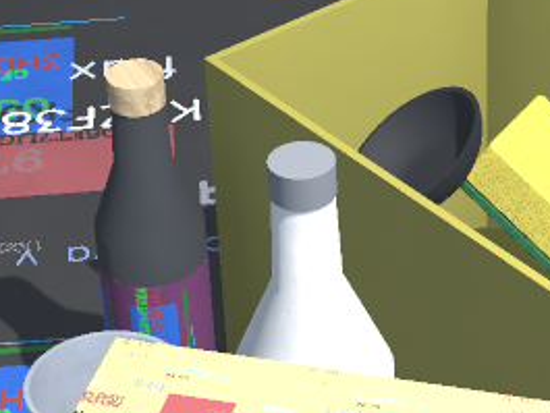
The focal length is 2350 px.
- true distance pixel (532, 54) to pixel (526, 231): 15.1 cm
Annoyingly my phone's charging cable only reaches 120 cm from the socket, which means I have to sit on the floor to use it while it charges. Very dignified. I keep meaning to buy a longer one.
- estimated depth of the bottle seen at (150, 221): 124.4 cm
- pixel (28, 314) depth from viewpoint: 143.9 cm
